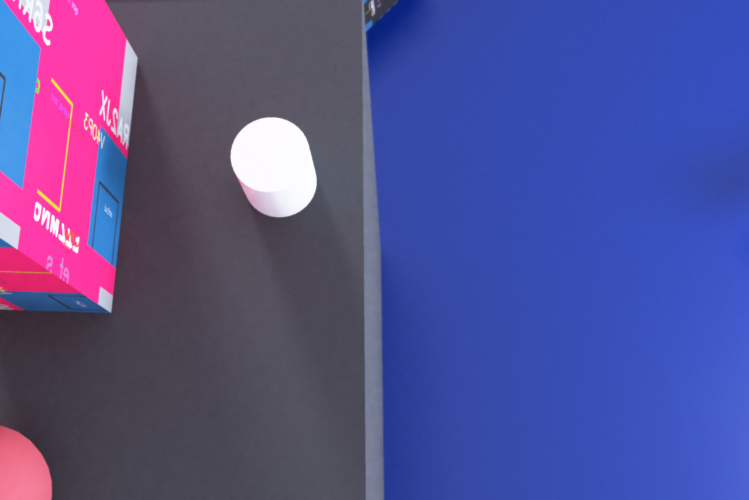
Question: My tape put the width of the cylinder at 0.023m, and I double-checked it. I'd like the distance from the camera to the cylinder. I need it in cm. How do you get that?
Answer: Real size = 2.3 cm (as stated)
Edge pixels: (239, 180), (310, 154)
Size in the image = sqrt((310 - 239)**2 + (180 - 154)**2) = 76 px
Focal length ~ 990 px
Distance from the camera = focal length * real size / size in the image = 990 * 2.3 / 76 = 30.0 cm
